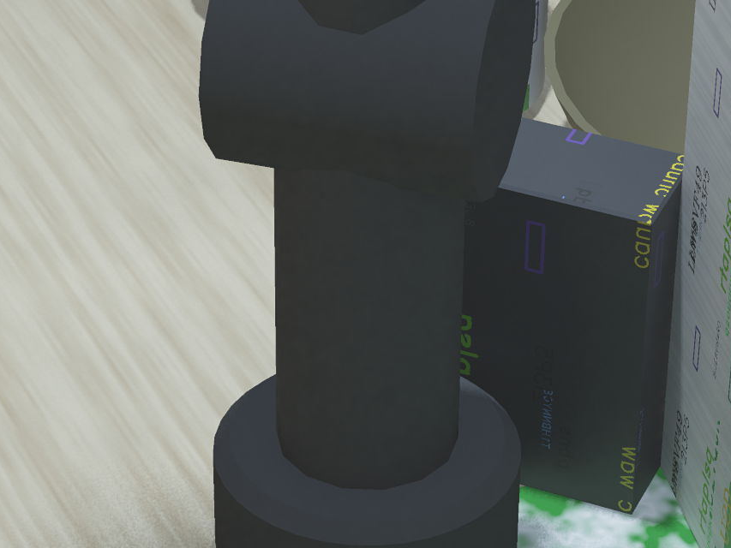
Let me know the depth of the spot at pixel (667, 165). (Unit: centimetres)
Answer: 75.1 centimetres
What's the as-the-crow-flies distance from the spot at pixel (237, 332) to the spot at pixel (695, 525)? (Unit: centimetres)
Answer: 14.4 centimetres
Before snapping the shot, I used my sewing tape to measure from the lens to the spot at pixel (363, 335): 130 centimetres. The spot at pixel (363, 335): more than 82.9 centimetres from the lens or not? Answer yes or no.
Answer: yes
